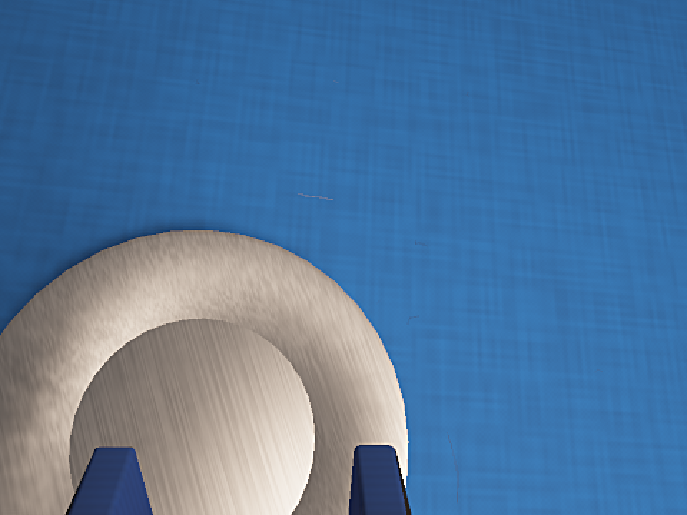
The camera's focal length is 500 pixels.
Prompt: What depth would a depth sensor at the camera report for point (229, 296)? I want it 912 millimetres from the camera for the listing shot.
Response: Approximately 245 millimetres.

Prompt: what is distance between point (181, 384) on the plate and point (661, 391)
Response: Approximately 258 millimetres.

